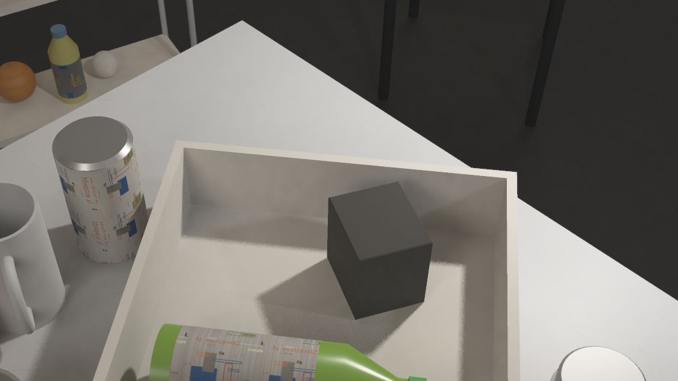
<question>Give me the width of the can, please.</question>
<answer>6.4 centimeters</answer>
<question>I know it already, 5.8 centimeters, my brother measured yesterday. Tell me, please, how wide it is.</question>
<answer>5.8 centimeters</answer>
